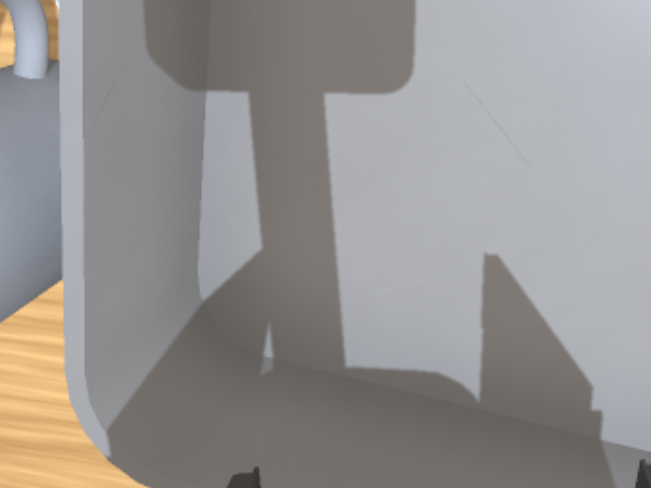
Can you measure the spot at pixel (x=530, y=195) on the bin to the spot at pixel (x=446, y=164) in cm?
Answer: 2.8
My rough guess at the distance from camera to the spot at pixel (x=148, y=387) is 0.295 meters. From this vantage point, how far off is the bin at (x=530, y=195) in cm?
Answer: 26.1
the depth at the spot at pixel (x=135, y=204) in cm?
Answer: 25.2
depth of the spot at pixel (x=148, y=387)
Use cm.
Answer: 27.3
